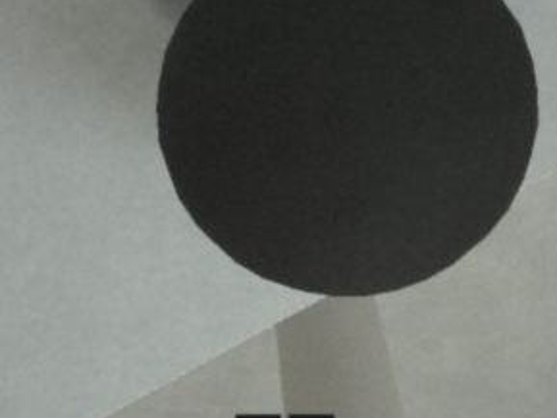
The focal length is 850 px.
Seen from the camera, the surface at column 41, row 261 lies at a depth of 21.5 cm.
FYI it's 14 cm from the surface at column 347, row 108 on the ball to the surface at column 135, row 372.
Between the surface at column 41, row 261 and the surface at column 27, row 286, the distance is 0.9 cm.
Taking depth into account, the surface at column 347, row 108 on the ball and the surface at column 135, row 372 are 14 cm apart.
